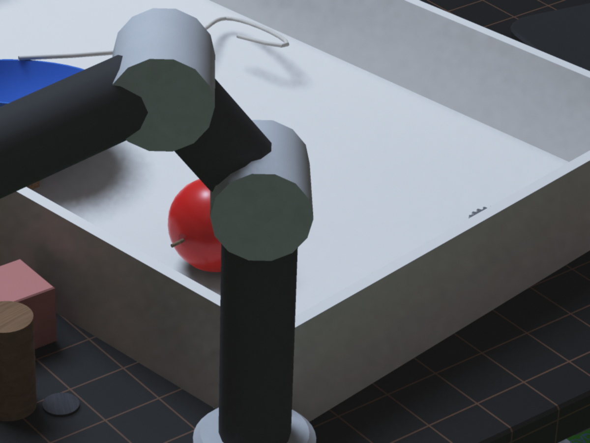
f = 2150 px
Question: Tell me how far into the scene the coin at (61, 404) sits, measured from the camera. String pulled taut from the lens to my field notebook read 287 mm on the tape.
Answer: about 1284 mm

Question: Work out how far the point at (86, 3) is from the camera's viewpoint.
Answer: about 1755 mm

